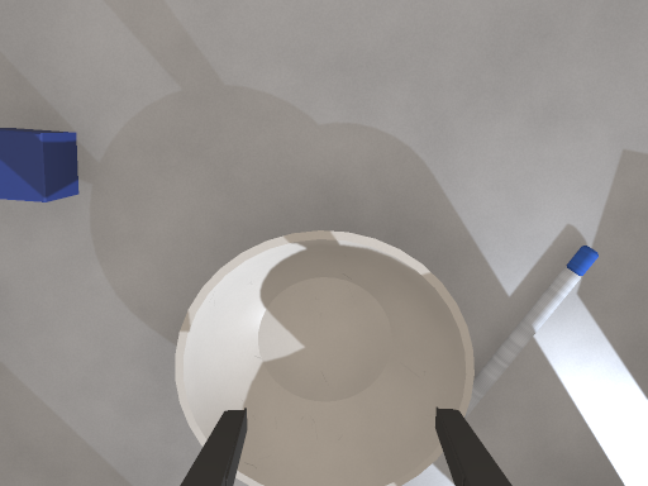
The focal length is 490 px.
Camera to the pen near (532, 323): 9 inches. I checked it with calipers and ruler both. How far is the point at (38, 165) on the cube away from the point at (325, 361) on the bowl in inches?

6

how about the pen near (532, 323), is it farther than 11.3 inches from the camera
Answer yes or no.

No

